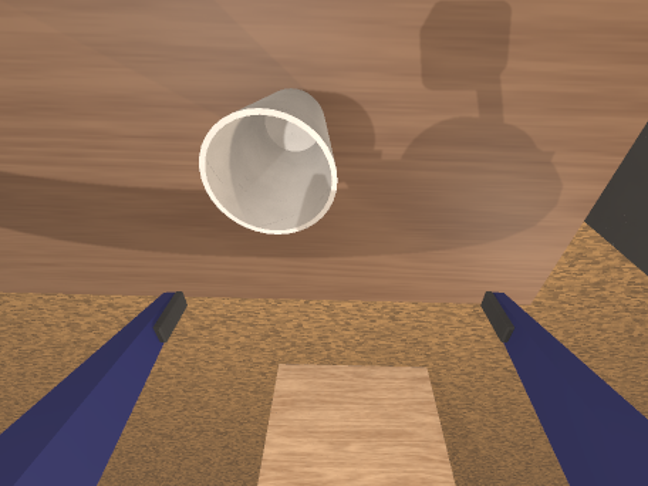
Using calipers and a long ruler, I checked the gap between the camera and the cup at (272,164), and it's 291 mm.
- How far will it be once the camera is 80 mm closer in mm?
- 211 mm
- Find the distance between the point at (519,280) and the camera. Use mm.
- 434 mm
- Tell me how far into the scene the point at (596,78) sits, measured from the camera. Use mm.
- 264 mm
